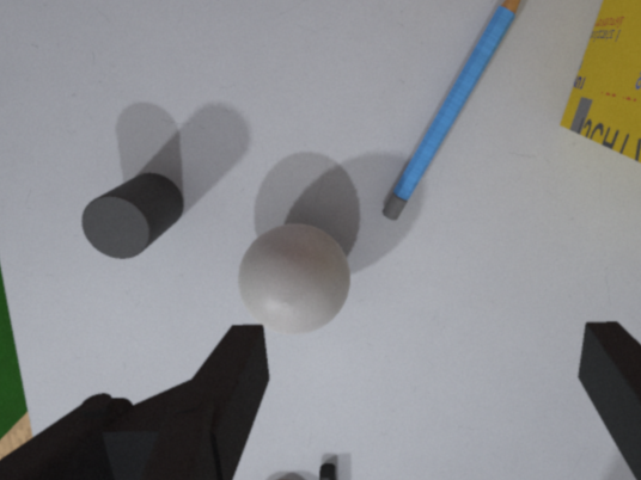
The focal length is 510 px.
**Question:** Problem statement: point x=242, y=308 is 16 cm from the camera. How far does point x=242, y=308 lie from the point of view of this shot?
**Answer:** 16 cm

